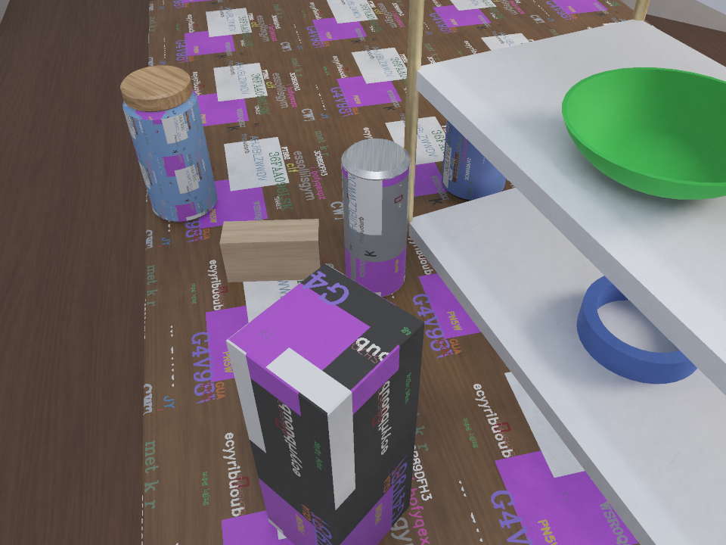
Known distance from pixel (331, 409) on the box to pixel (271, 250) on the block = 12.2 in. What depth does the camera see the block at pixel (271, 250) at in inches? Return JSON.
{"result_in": 22.5}
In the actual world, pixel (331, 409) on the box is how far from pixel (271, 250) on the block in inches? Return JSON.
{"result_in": 12.2}
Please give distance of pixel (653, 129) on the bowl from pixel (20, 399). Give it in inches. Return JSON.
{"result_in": 54.1}
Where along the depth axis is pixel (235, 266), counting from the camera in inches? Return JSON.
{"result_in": 22.9}
